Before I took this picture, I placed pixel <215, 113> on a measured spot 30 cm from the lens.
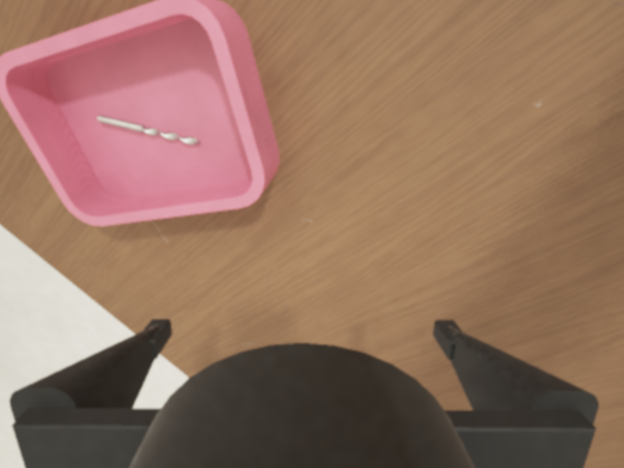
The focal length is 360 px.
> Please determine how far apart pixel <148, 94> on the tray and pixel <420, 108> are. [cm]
22.2 cm
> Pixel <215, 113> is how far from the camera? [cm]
30 cm
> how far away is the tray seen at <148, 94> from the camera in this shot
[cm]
30.2 cm
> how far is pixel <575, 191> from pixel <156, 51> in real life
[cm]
34.3 cm
